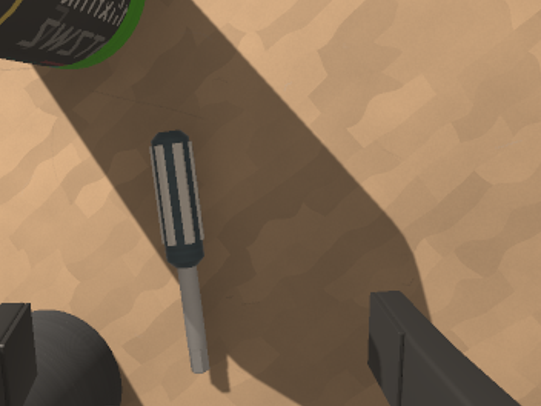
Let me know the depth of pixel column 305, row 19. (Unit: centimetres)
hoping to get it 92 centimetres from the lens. roughly 21.4 centimetres
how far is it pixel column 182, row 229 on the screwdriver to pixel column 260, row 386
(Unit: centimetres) roughly 7.4 centimetres
